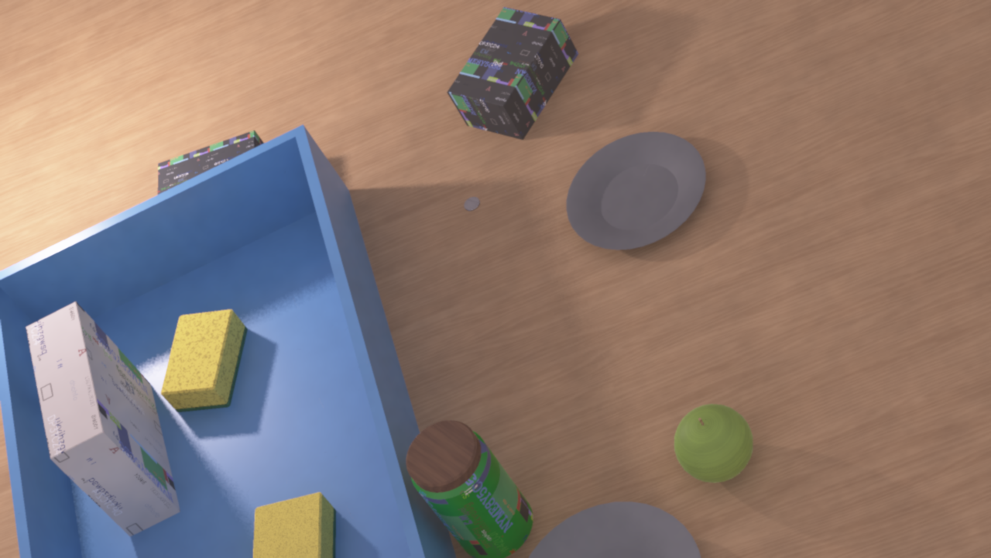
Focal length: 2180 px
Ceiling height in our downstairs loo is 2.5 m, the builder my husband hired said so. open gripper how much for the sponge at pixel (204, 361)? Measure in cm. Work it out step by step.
Depth: about 236.3 cm
Edge pixels: (170, 352), (239, 368)
Apparent size = sqrt((239 - 170)^2 + (368 - 352)^2) = 71 px
Real size = depth * apparent size / focal length = 236.3 * 71 / 2180 = 7.7 cm
